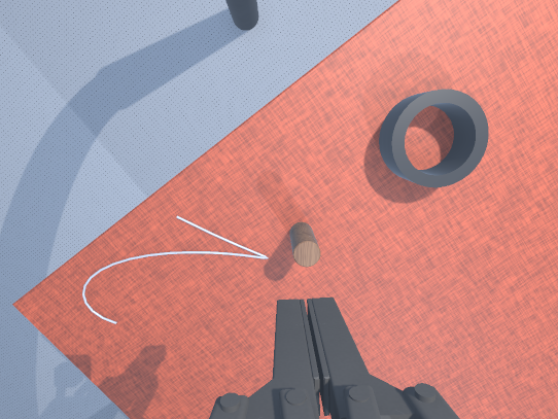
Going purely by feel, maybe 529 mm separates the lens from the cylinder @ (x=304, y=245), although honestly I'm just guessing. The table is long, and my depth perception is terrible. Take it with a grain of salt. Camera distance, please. 381 mm
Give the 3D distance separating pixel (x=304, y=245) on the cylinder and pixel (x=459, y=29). 298 mm
